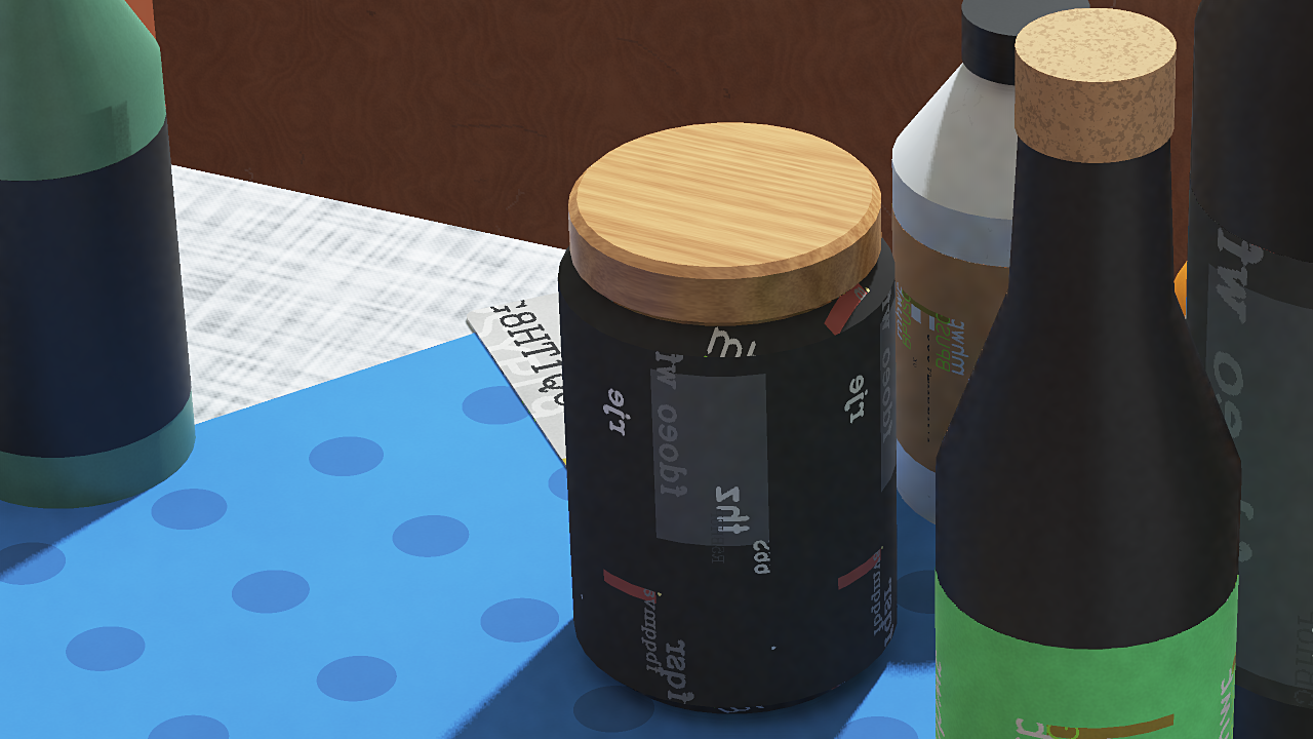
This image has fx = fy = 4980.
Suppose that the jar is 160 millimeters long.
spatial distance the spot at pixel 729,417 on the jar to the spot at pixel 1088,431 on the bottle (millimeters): 196
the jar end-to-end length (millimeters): 160
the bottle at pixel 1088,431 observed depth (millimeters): 1124
